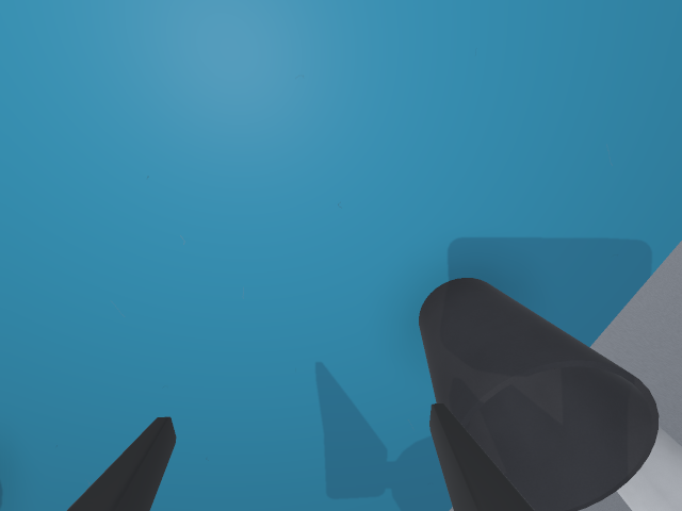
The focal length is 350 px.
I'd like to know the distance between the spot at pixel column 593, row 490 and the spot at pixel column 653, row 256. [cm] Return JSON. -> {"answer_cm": 17.2}
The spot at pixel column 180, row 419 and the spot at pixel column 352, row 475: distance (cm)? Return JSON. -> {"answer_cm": 15.5}
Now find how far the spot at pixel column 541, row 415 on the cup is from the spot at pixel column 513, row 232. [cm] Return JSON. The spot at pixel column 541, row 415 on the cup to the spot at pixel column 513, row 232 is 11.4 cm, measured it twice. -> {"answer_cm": 11.4}
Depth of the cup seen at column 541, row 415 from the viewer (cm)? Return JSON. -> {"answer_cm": 20.5}
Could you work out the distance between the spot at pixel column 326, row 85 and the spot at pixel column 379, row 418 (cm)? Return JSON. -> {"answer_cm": 25.1}
